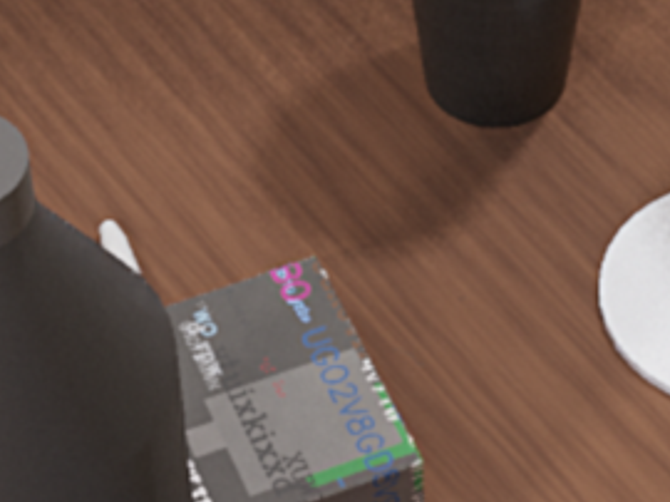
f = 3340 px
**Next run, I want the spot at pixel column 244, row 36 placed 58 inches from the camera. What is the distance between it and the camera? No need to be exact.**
approximately 48 inches

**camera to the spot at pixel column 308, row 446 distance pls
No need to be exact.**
approximately 42 inches

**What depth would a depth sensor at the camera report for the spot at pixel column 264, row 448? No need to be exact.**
approximately 42 inches

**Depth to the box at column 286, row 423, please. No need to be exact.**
approximately 42 inches

